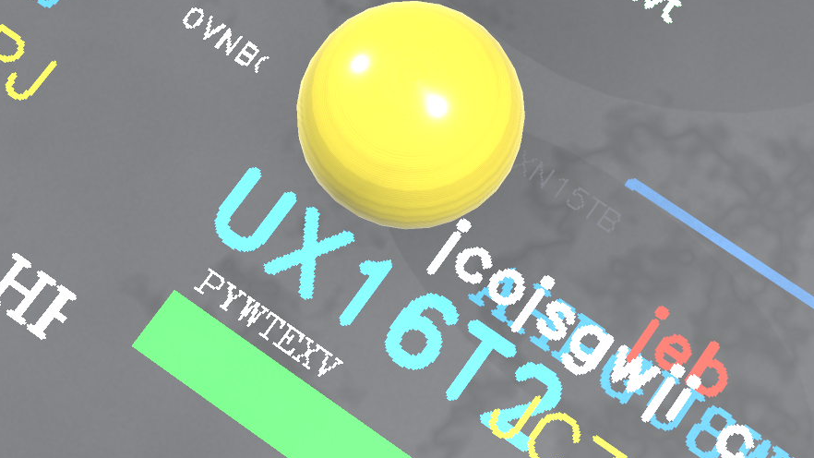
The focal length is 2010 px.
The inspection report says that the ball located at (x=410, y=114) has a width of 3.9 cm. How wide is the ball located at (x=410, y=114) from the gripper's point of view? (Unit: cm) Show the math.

Actual span = 3.9 cm (your figure)
No estimate is needed, so the answer is 3.9 cm.
